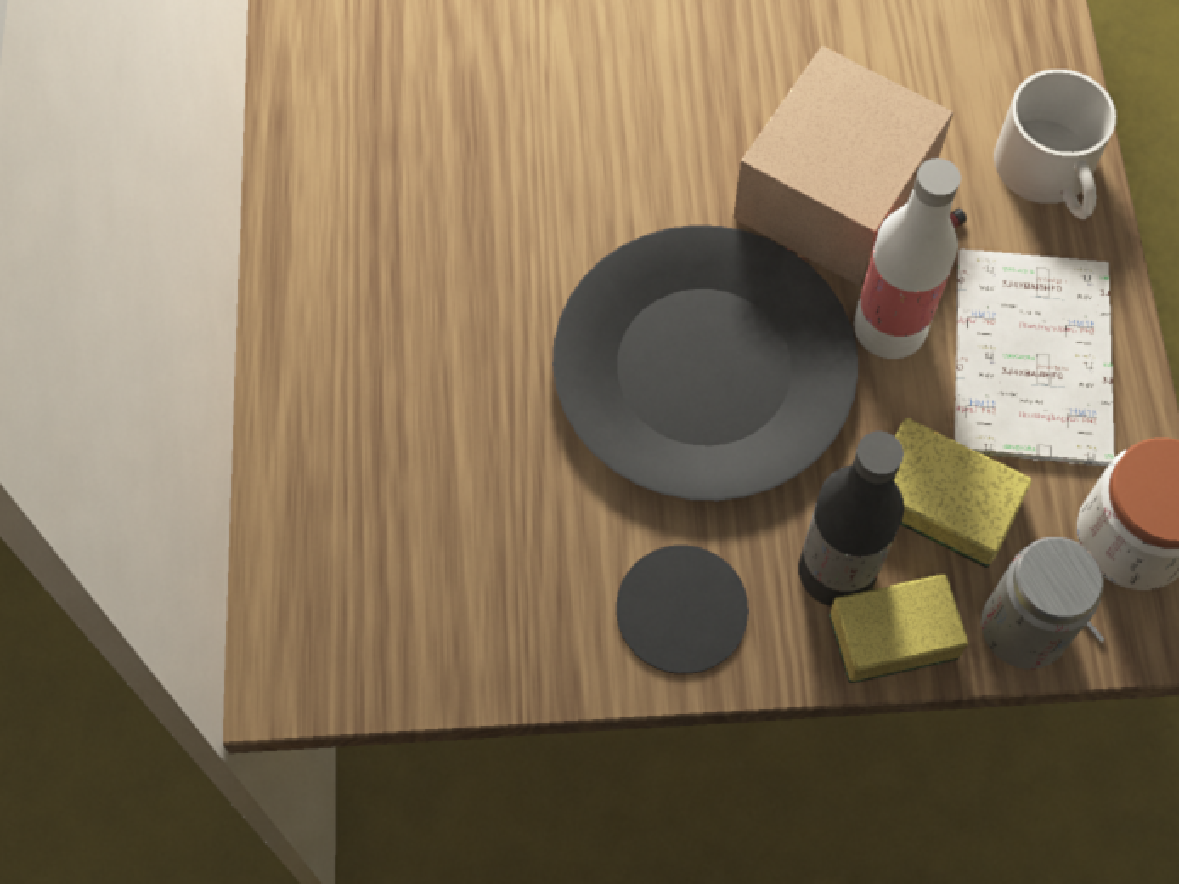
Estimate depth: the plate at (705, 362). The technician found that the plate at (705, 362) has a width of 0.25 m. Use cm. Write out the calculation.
Actual size ≈ 25.0 cm (given)
Edge pixels: (552, 362), (857, 362)
Apparent size = 857 − 552 = 305 px
Focal length ≈ 1770 px
Depth = focal length × actual size / apparent size = 1770 × 25.0 / 305 = 145.1 cm
